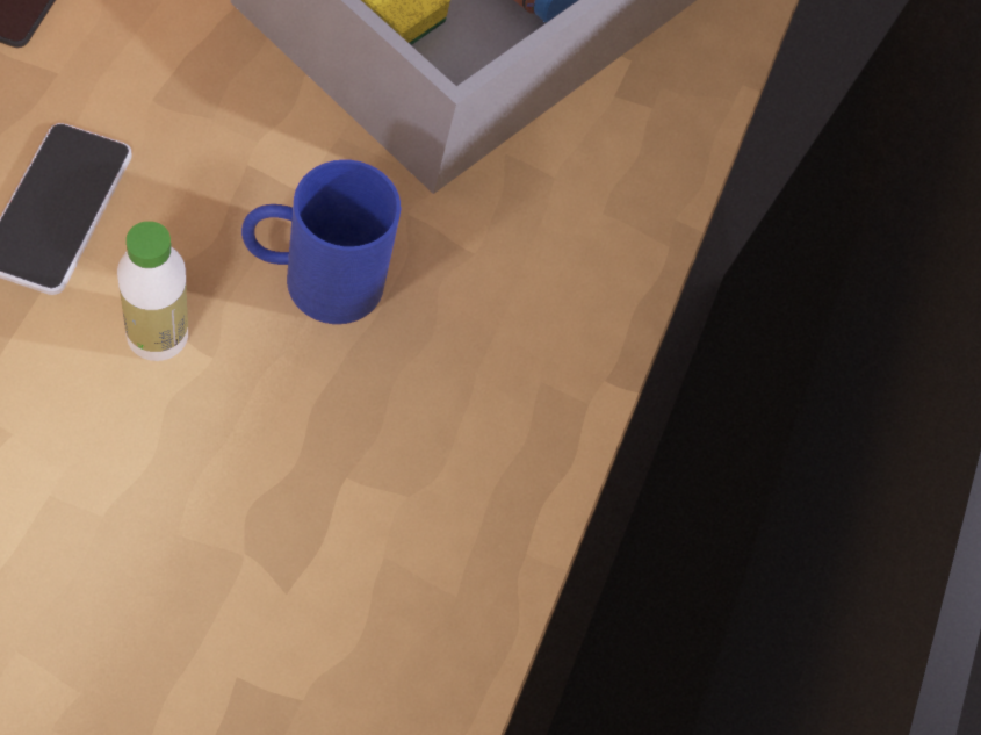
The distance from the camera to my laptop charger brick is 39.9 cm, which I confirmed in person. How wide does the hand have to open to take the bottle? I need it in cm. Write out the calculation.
Depth ≈ 90.9 cm
Endpoints: (119, 292), (184, 289)
Apparent size = sqrt((184 - 119)^2 + (292 - 289)^2) = 65 px
Focal length ≈ 1310 px
Actual size = depth * apparent size / focal length = 90.9 * 65 / 1310 = 4.5 cm
